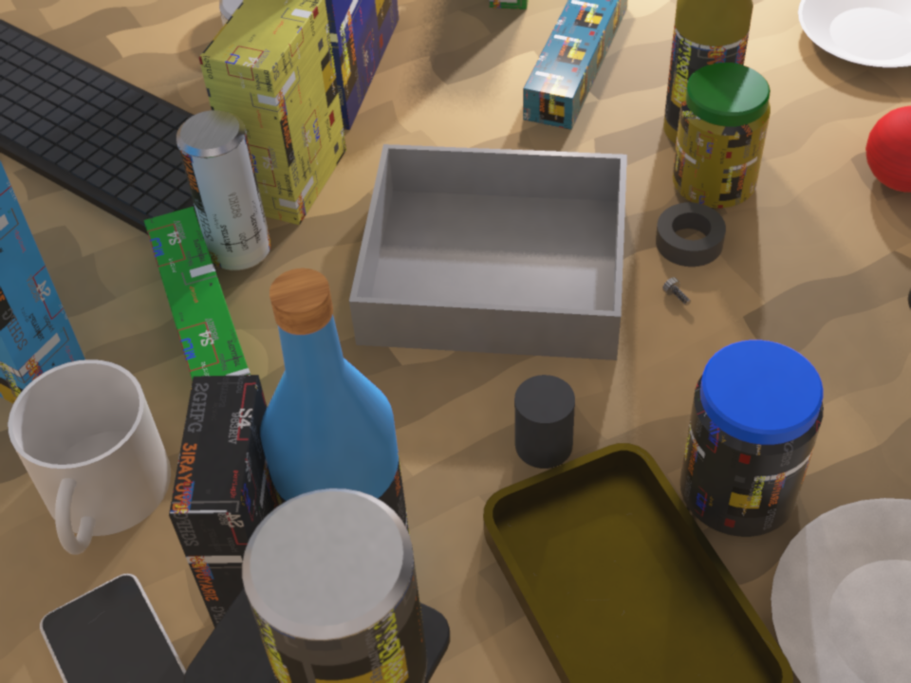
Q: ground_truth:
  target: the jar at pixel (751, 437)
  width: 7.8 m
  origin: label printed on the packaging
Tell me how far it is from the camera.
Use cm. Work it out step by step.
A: 7.8 m can't be right, so I'll go by the picture.
True span ≈ 7.8 cm
Opposite edges: (690, 420), (810, 455)
Apparent span = √((810 - 690)² + (455 - 420)²) = 125 px
Focal length ≈ 1270 px
Distance from the camera = focal length · true span / apparent span = 1270 · 7.8 / 125 = 79.2 cm
